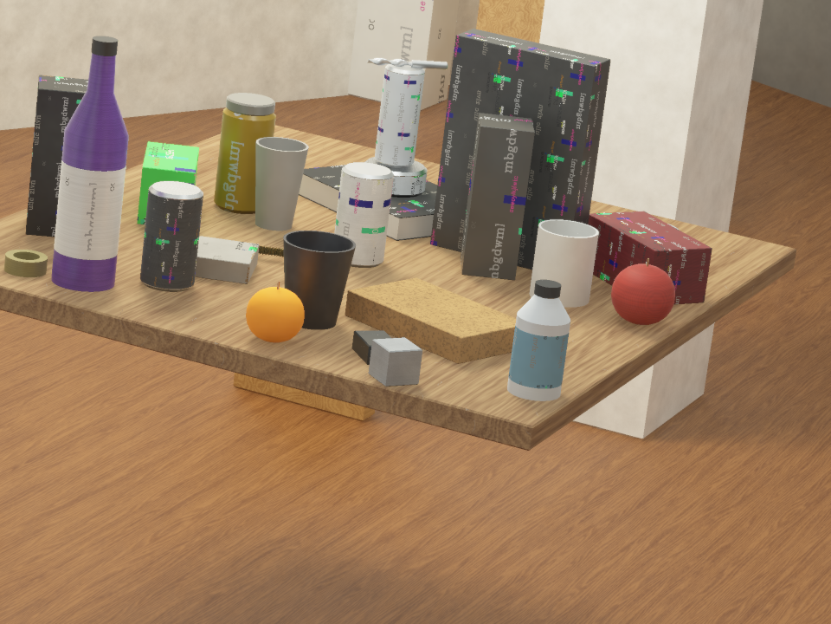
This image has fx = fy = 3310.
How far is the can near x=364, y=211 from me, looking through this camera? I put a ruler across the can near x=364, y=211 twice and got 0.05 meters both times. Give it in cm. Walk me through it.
Physical span ~ 5.0 cm (given)
Opposite edges: (336, 212), (388, 218)
Span in the image = sqrt((388 - 336)**2 + (218 - 212)**2) = 52 px
Depth = focal length * physical span / span in the image = 3310 * 5.0 / 52 = 318.3 cm
